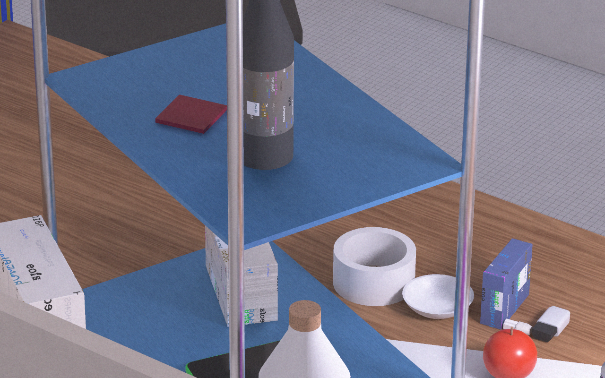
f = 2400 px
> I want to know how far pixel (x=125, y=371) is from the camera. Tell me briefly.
Pixel (x=125, y=371) is at a depth of 1.85 meters.
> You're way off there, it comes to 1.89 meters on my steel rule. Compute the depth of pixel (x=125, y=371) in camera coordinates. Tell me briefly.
Along the camera's viewing axis, pixel (x=125, y=371) is 1.89 meters out.
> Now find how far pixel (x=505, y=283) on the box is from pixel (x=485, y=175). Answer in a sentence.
From pixel (x=505, y=283) on the box to pixel (x=485, y=175) it is 1.93 meters.
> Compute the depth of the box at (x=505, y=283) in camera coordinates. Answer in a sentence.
The distance between the lens and the box at (x=505, y=283) is 2.8 meters.
